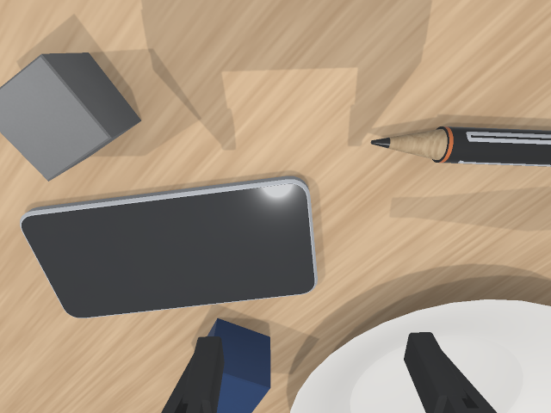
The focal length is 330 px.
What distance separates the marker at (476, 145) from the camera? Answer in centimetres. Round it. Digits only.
15
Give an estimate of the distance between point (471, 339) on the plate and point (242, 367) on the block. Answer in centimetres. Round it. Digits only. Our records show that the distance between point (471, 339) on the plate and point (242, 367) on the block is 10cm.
10
